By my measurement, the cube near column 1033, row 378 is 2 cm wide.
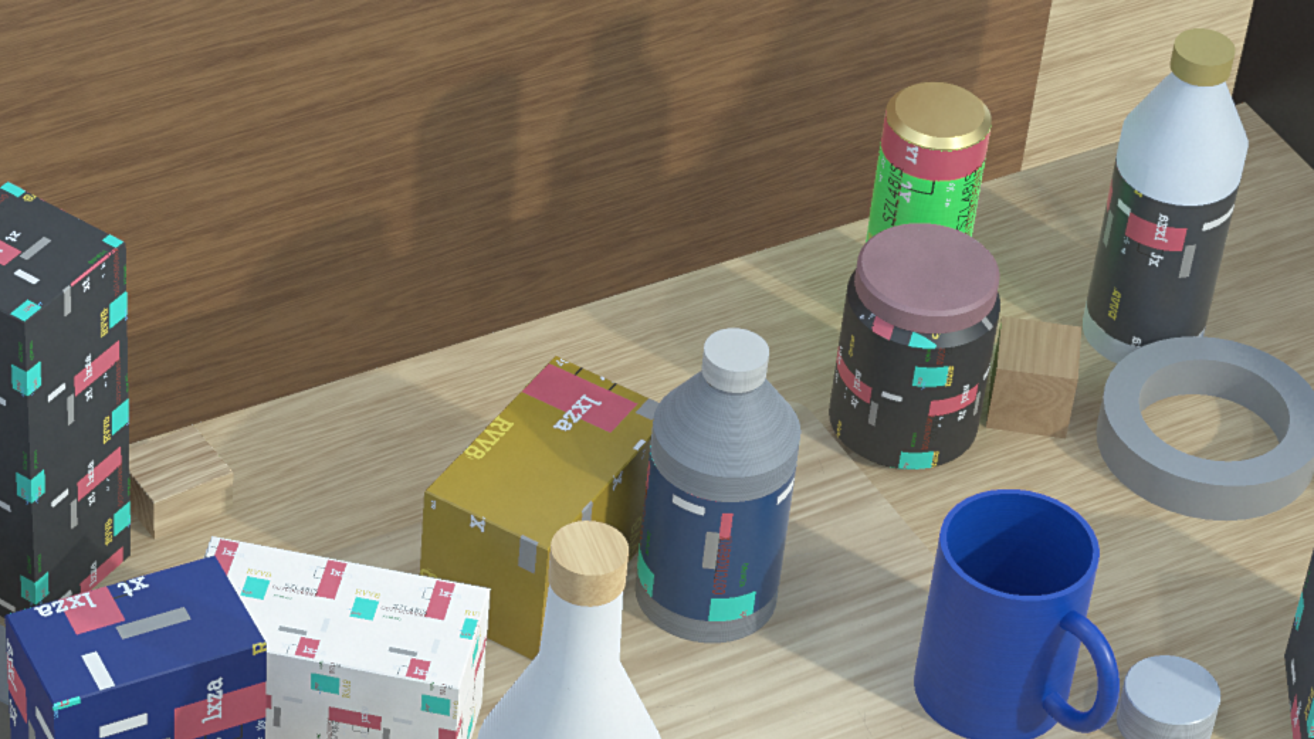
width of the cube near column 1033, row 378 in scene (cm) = 2
